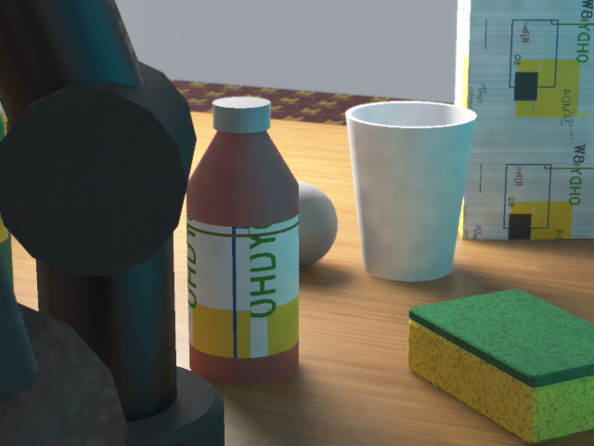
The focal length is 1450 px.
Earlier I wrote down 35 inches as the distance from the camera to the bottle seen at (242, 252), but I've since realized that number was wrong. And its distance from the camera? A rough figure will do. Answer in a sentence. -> The camera is 29 inches from the bottle seen at (242, 252).
